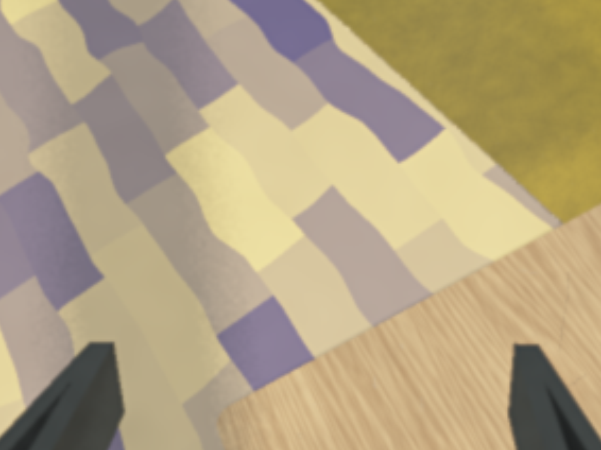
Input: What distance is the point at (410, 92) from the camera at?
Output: 53.5cm
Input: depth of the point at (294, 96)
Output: 56.4cm
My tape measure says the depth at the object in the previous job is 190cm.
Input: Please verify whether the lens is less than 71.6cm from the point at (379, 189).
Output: Yes
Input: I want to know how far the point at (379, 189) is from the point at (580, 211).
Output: 105.9cm
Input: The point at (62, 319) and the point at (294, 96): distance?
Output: 20.9cm
